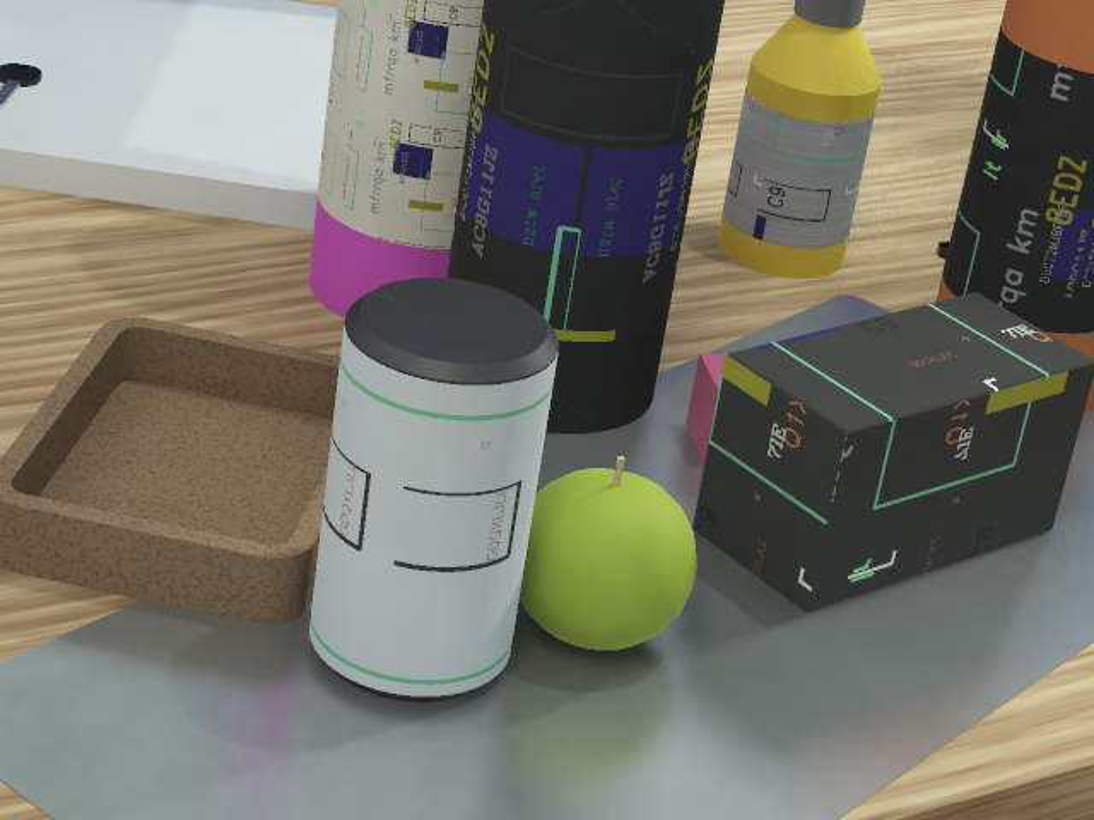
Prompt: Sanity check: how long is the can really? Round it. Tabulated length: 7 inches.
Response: 7 inches

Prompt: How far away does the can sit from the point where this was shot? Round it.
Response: 41 inches

